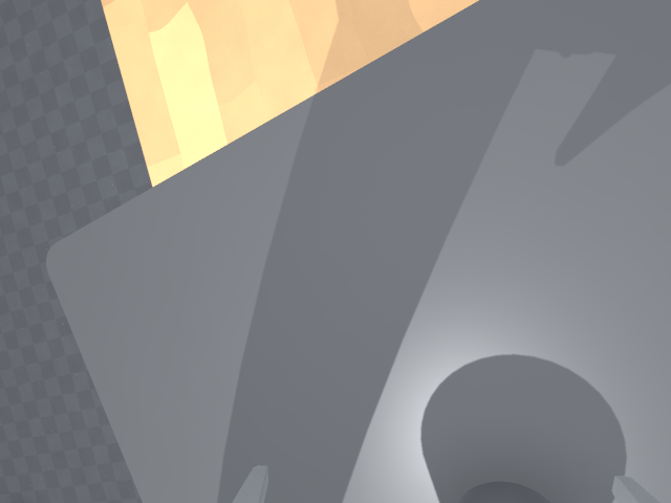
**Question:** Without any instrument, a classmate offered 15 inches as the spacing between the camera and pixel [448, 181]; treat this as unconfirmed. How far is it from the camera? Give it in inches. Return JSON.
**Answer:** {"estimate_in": 9.2}

